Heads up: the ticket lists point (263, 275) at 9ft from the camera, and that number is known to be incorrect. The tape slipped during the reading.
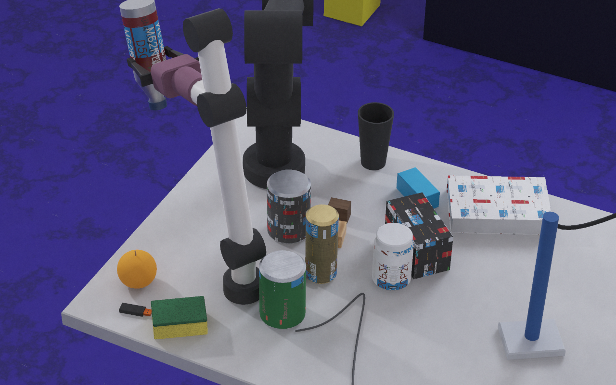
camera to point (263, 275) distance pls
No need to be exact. About 7ft.
